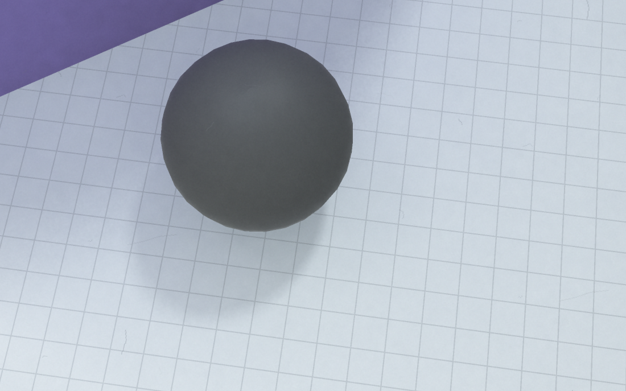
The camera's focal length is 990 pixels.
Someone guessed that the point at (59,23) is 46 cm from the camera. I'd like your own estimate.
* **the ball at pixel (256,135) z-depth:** 31.1 cm
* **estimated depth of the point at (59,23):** 36.4 cm
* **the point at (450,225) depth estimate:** 36.9 cm
